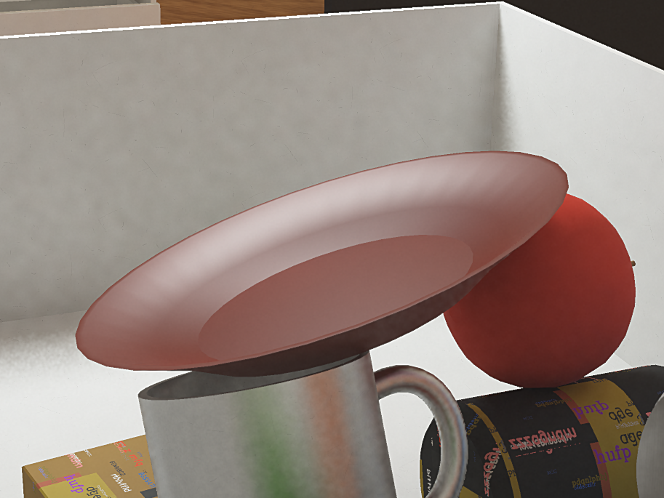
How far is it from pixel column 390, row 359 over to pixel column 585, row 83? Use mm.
The distance is about 190 mm.
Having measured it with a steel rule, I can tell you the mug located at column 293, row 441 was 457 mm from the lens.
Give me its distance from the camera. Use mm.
According to the information above, 457 mm.
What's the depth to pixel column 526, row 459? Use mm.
It's 559 mm away.
